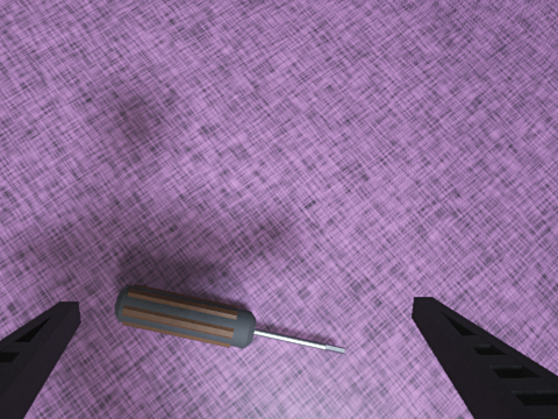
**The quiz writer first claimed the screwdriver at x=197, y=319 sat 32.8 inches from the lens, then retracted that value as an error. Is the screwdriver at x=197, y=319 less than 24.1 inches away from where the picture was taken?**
Yes.

